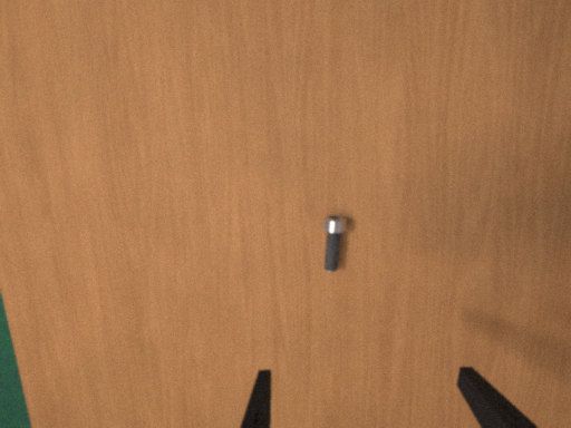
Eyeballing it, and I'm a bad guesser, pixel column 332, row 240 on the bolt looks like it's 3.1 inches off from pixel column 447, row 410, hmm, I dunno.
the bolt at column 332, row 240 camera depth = 8.8 inches
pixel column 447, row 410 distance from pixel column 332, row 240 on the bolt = 5.8 inches
